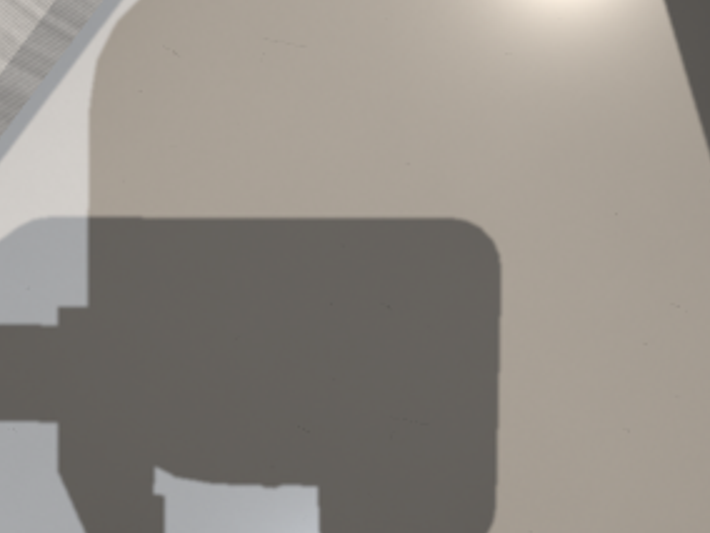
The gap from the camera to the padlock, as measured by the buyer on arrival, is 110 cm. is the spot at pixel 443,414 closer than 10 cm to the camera Nope
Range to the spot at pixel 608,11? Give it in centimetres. ~11.6 cm
